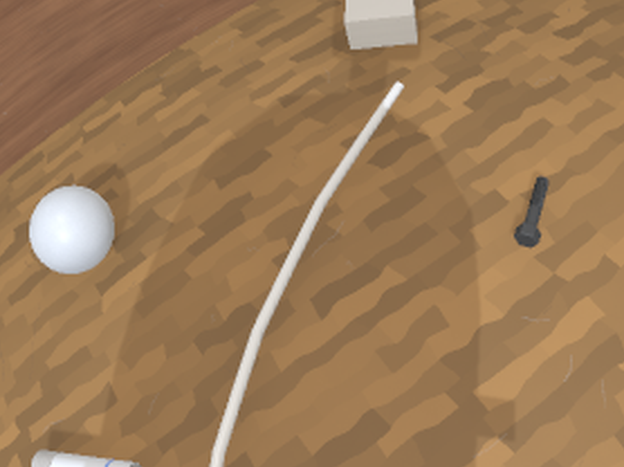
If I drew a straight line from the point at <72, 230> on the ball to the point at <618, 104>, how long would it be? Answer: 26.9 centimeters
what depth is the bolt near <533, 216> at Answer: The camera is 21.6 centimeters from the bolt near <533, 216>.
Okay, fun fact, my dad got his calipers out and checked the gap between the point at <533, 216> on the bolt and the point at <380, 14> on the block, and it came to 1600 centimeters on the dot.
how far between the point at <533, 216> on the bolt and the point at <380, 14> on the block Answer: Roughly 15.1 centimeters. The 1600 centimeters figure must have the wrong number or unit.
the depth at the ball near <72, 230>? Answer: Somewhere near 23.8 centimeters.
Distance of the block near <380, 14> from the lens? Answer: The block near <380, 14> sits about 29.7 centimeters away.
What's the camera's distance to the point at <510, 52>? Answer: It's 28.7 centimeters away.
